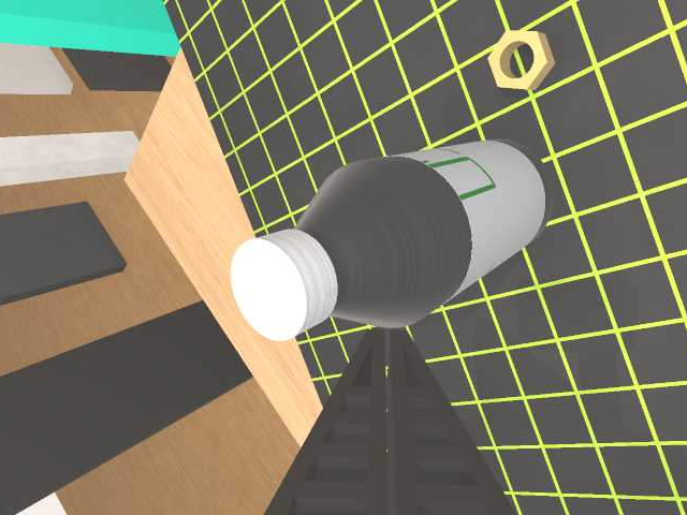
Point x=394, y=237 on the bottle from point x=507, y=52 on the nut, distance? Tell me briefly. Between point x=394, y=237 on the bottle and point x=507, y=52 on the nut, the distance is 14.4 cm.
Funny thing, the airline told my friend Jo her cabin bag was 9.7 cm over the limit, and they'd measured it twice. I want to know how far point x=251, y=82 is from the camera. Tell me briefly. The distance from the camera to point x=251, y=82 is 36.2 cm.
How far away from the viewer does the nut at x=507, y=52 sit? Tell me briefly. The camera is separated from the nut at x=507, y=52 by 23.9 cm.
